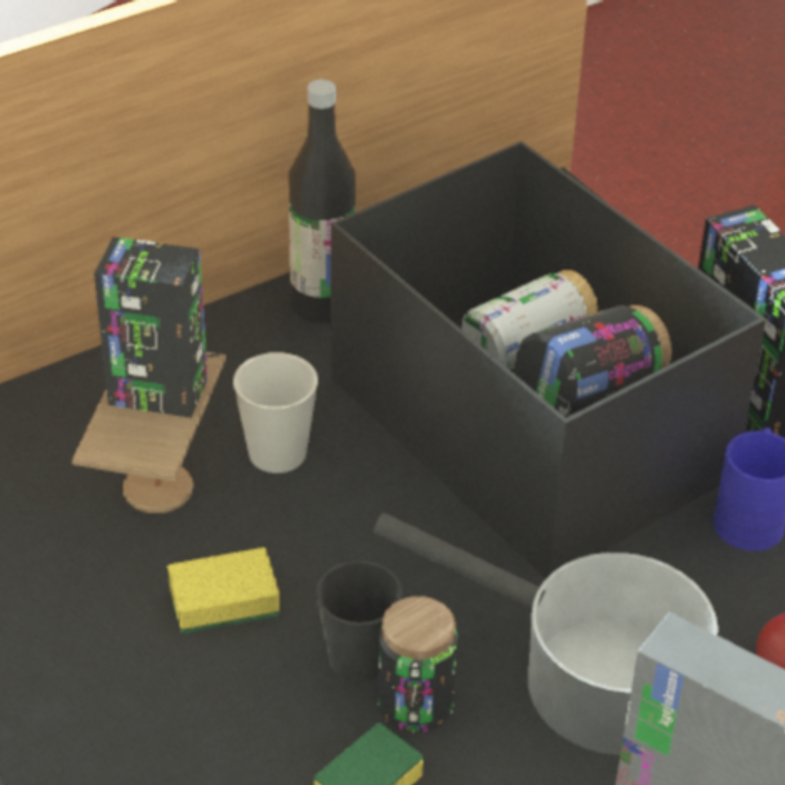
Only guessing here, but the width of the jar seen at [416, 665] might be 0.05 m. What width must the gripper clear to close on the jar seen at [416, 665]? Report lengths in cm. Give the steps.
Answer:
Distance ≈ 174.8 cm
Edge pixels: (380, 663), (455, 665)
Size in pixels = √((455 - 380)² + (665 - 663)²) = 75 px
Focal length ≈ 1920 px
Physical size = distance · size in pixels / focal length = 174.8 · 75 / 1920 = 6.8 cm
